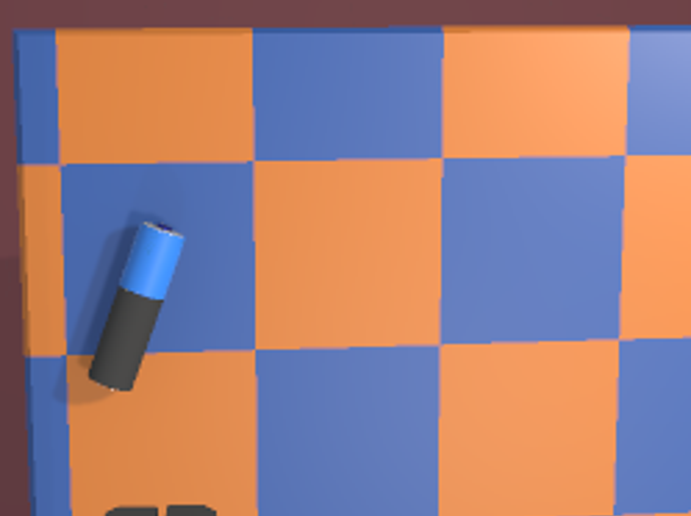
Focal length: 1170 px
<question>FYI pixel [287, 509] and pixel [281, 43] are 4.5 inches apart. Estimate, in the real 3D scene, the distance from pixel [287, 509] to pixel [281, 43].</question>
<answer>4.5 inches.</answer>
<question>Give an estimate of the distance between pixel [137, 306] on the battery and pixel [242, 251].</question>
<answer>1.2 inches.</answer>
